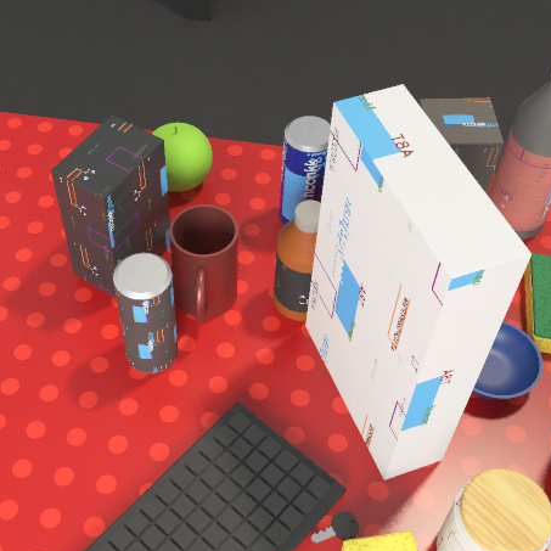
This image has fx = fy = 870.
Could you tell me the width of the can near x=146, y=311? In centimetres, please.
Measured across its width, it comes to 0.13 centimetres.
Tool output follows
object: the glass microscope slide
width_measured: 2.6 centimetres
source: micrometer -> I think there's been a mix-up: it looks like 5 centimetres, not 0.13 centimetres.
